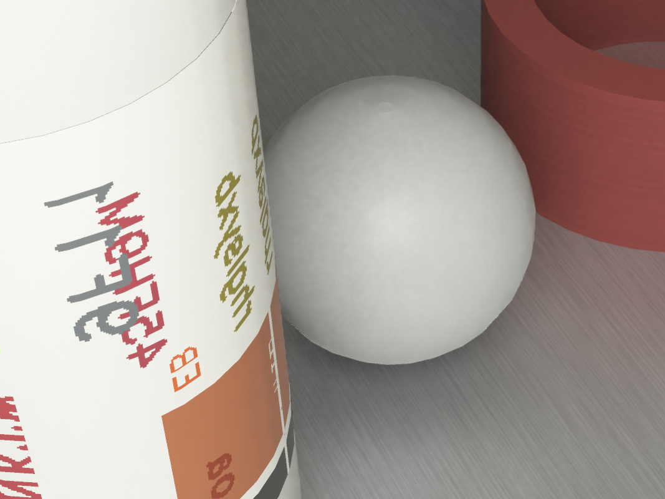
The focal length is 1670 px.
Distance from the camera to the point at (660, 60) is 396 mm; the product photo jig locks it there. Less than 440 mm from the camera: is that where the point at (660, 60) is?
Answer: yes
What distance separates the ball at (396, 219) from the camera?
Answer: 293 mm
